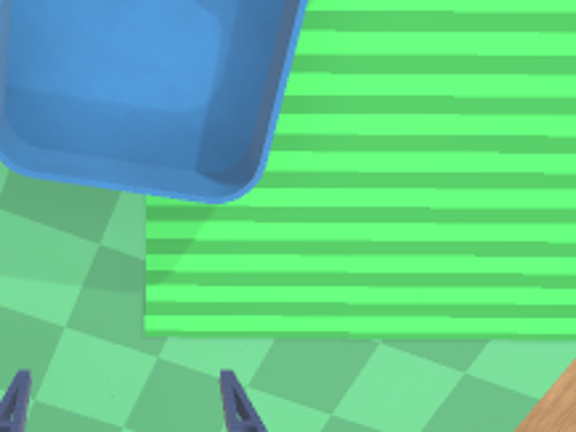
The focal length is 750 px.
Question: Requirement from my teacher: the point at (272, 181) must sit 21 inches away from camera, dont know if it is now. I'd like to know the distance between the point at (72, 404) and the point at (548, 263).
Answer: 11 inches

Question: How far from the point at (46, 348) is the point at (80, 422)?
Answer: 2.3 inches

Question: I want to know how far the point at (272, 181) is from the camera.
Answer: 15.5 inches

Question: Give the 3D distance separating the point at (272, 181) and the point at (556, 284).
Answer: 6.8 inches

